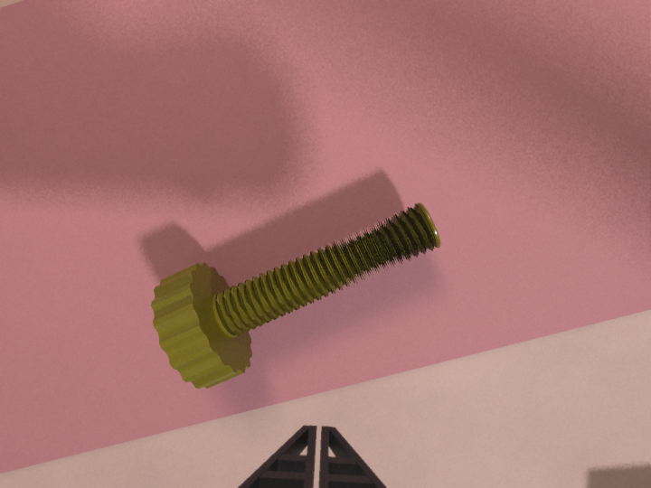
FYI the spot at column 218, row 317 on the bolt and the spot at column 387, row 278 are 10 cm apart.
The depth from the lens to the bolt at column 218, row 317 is 21 cm.
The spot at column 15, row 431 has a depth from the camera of 27 cm.
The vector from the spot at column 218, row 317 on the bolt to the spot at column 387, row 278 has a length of 10 cm.
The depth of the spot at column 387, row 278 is 25 cm.
